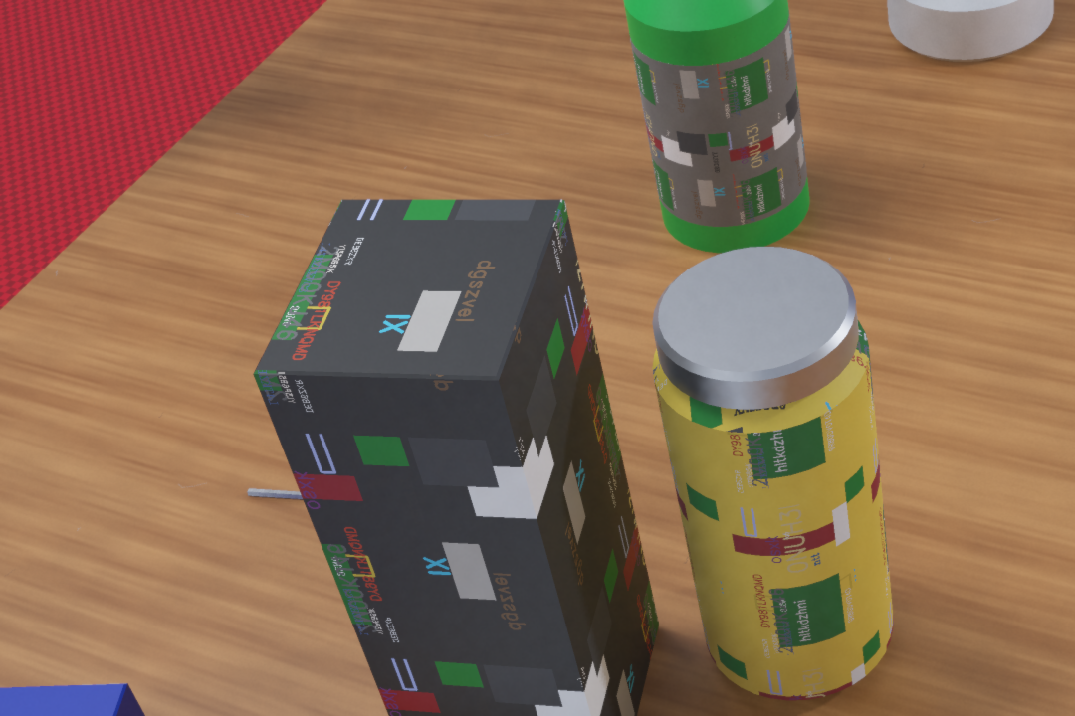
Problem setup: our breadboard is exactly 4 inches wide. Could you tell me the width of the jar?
2.5 inches

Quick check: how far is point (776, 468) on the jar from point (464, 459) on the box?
3.9 inches

